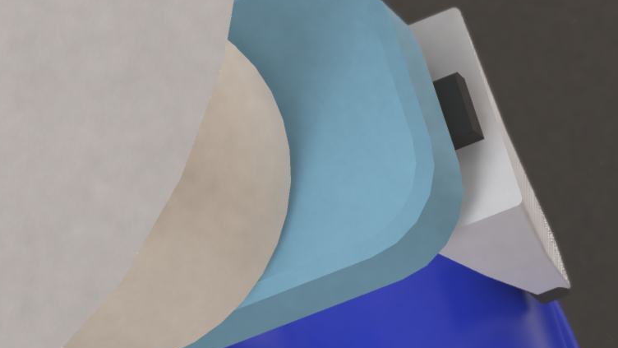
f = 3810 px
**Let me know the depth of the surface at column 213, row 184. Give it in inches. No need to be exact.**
approx. 25 in

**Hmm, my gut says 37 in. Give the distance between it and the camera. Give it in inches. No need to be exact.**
approx. 25 in

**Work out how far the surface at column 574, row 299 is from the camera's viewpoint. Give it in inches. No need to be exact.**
approx. 93 in

